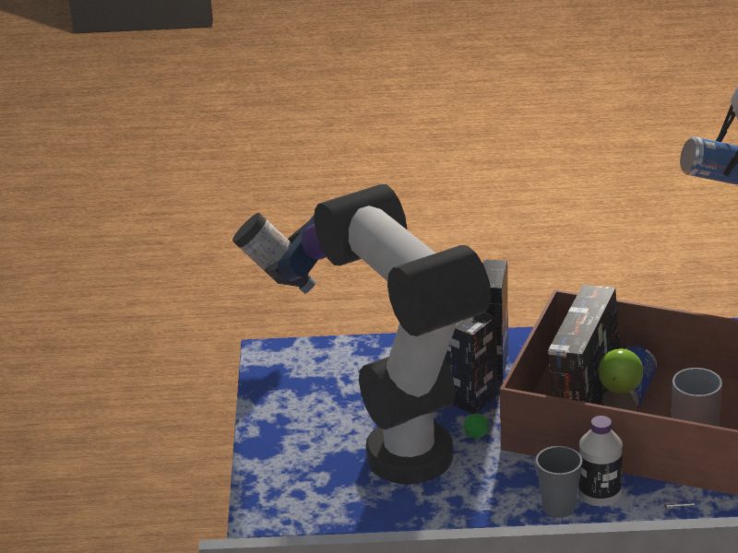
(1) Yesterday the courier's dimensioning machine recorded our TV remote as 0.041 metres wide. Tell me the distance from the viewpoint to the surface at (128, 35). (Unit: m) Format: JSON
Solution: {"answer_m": 6.35}
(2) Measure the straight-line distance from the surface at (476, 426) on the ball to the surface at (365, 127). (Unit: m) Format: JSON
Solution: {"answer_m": 2.62}
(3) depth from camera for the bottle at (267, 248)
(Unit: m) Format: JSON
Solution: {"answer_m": 3.44}
